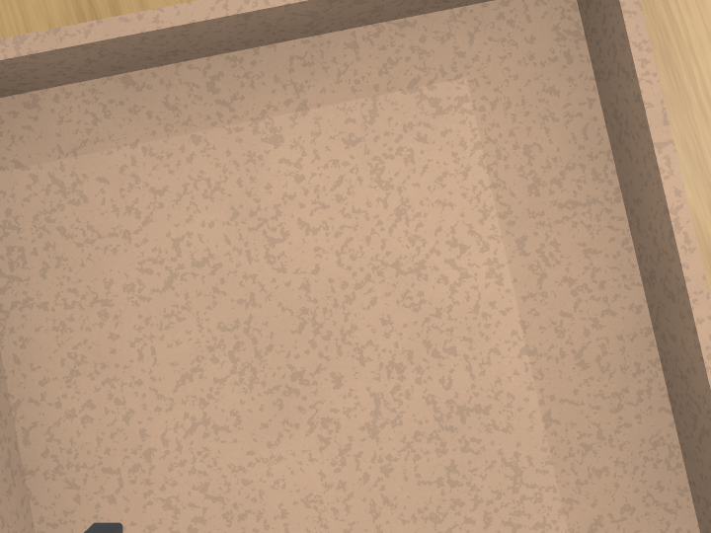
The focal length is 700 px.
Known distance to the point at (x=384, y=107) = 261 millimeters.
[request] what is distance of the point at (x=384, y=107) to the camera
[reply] 261 millimeters
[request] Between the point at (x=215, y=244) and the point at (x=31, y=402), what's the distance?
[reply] About 87 millimeters
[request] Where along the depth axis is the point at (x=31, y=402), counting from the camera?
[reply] About 251 millimeters
